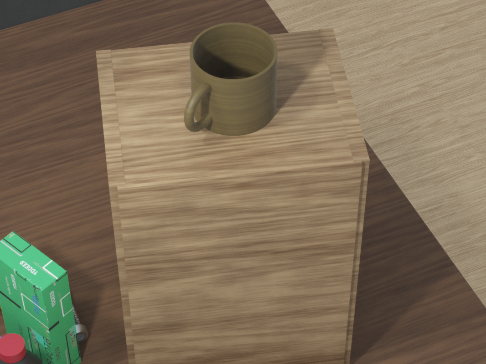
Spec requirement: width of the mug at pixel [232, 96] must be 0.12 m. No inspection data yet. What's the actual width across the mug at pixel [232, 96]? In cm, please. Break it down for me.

Depth ≈ 133.8 cm
Edge pixels: (190, 75), (276, 82)
Apparent size = √((276 - 190)² + (82 - 75)²) = 86 px
Focal length ≈ 1340 px
Real size = depth × apparent size / focal length = 133.8 × 86 / 1340 = 8.6 cm
